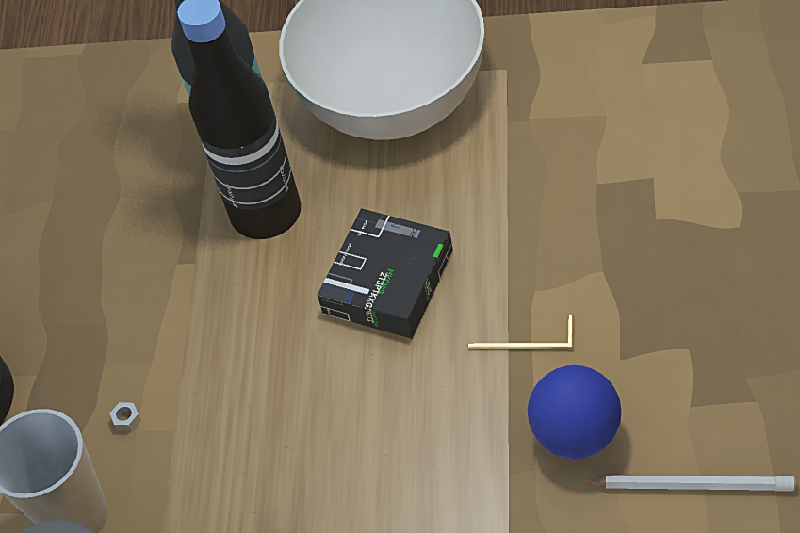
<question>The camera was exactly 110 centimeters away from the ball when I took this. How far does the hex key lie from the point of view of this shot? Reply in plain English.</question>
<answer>The depth is 120 centimeters.</answer>
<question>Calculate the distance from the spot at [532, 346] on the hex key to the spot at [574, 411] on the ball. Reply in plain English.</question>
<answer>11.3 centimeters</answer>
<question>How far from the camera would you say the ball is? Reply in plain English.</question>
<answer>The depth is 110 centimeters.</answer>
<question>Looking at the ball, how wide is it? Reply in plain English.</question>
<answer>6.5 centimeters wide.</answer>
